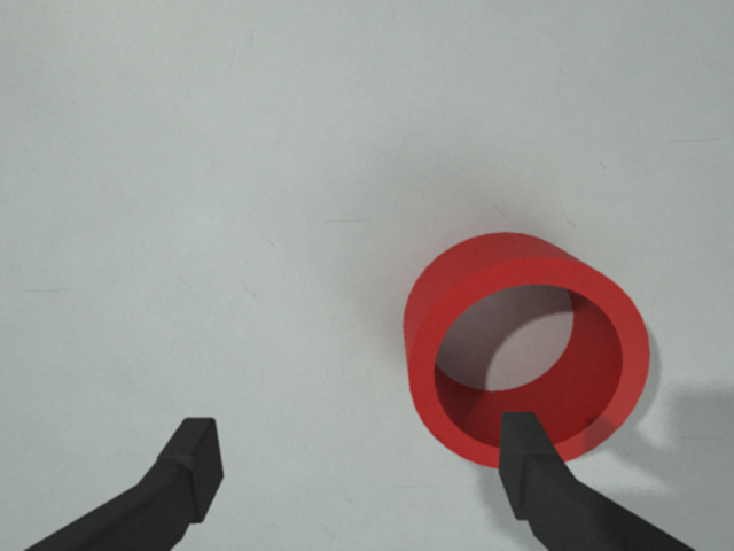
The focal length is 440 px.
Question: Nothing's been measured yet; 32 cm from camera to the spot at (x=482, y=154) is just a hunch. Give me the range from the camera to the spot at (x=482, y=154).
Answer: approximately 20.3 cm

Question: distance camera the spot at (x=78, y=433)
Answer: approximately 25.4 cm

